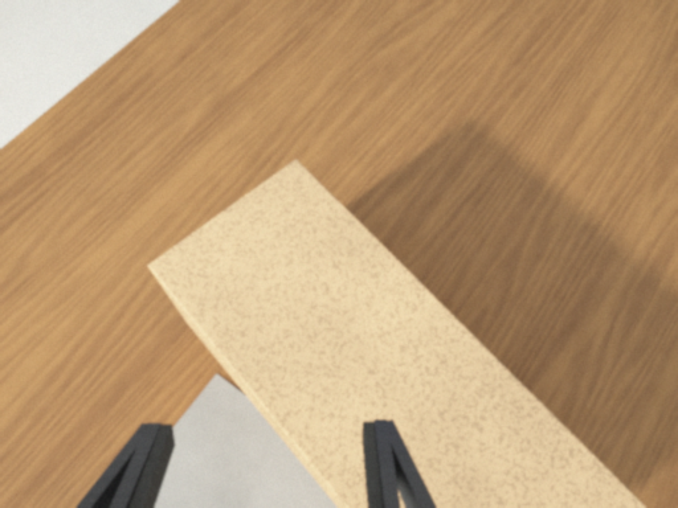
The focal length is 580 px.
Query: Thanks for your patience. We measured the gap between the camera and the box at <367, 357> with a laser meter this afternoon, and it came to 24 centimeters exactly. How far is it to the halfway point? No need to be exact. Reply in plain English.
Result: That comes to 12 centimeters.
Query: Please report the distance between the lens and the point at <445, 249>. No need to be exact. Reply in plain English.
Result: That's 36 centimeters.
